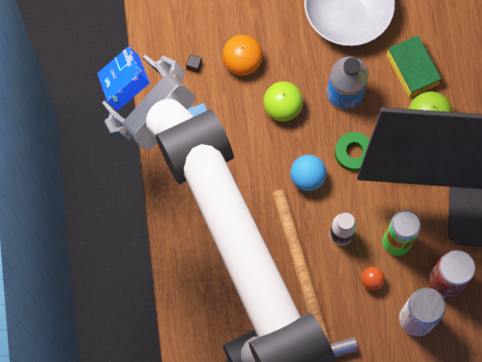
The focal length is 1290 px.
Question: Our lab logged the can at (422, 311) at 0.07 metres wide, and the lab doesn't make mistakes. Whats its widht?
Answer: The stated value is 0.07 metres.

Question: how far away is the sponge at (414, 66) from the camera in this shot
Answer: 2.69 metres from the camera.

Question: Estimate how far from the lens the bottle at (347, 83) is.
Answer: That's 2.59 metres.

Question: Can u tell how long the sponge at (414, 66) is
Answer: 0.11 metres.

